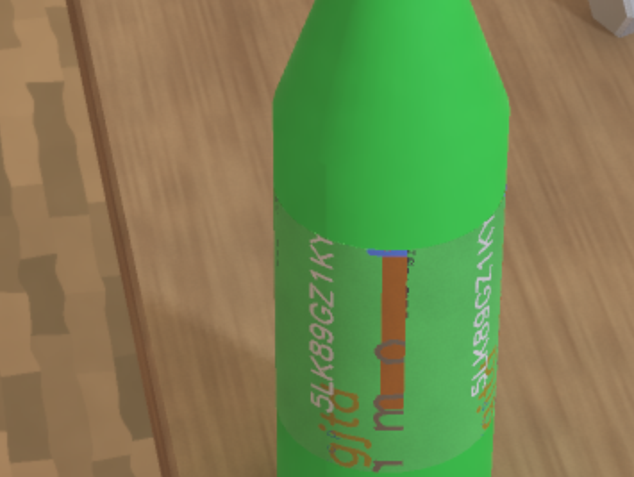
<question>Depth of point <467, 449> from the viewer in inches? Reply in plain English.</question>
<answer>Roughly 29.4 inches from the viewpoint.</answer>
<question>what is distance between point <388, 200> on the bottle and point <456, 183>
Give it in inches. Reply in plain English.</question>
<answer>Roughly 0.7 inches in a straight line.</answer>
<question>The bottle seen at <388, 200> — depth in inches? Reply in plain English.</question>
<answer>That's 26.9 inches.</answer>
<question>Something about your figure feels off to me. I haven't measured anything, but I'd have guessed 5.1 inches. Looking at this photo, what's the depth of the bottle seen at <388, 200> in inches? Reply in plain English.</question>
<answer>It's 26.9 inches away.</answer>
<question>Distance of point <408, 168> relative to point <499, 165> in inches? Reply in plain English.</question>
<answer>My estimate is 1.2 inches.</answer>
